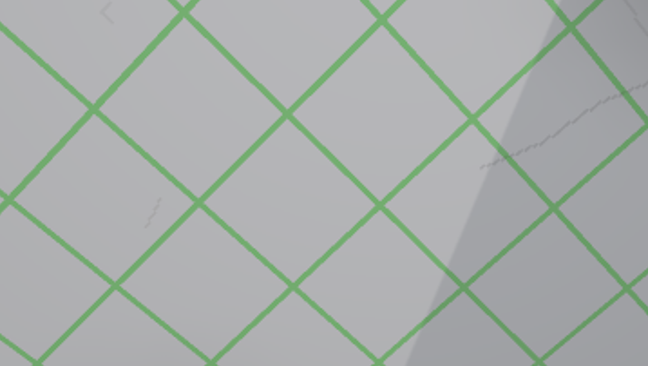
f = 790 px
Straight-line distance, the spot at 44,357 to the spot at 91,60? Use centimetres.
7.1cm
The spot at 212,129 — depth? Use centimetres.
17.7cm
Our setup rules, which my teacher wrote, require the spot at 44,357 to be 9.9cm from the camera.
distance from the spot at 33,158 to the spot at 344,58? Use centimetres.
7cm
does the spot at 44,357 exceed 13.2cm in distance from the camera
Yep
